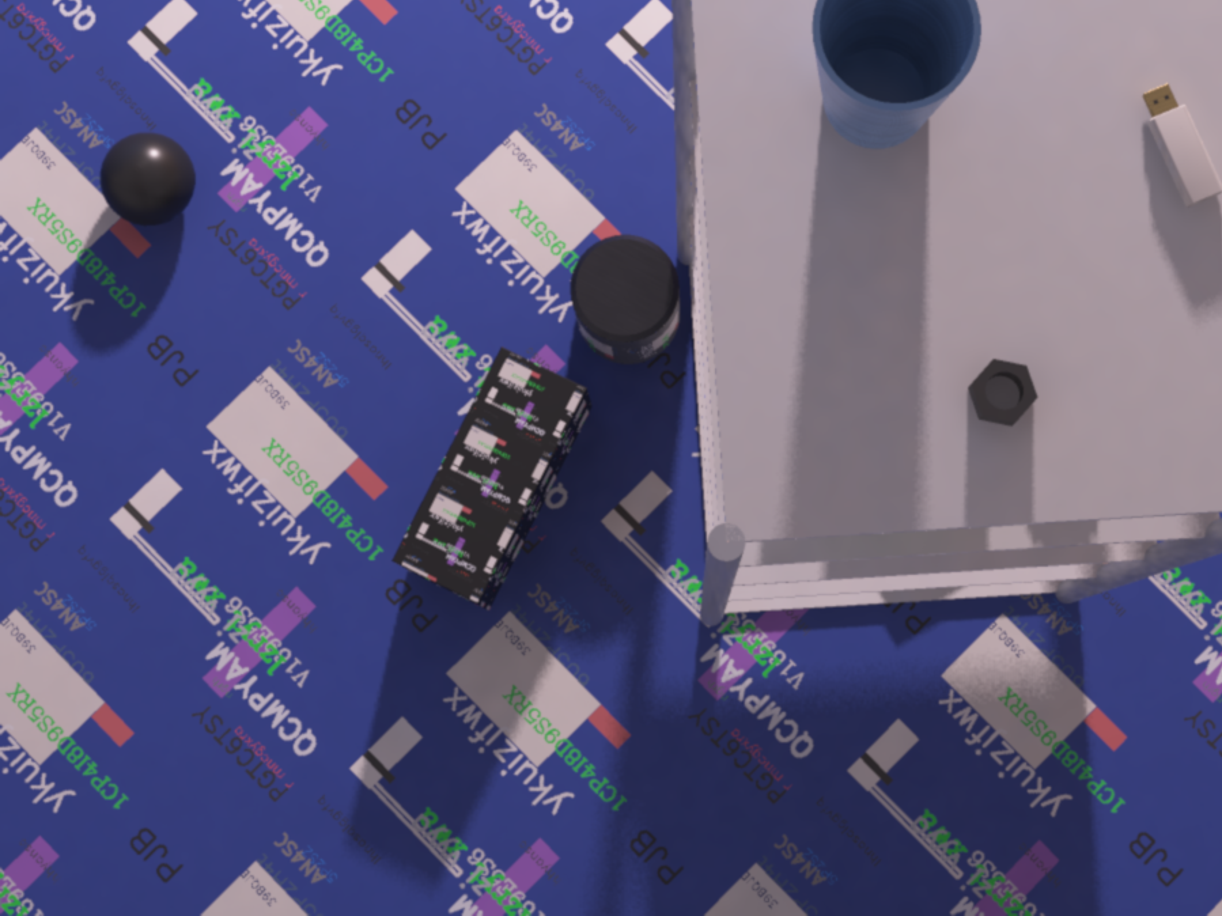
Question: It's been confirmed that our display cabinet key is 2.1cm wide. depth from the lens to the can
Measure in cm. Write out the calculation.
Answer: Actual size ≈ 7.2 cm
Edge pixels: (571, 299), (678, 299)
Apparent size = 678 − 571 = 107 px
Focal length ≈ 2450 px
Depth = focal length × actual size ÷ apparent size = 2450 × 7.2 ÷ 107 = 164.9 cm
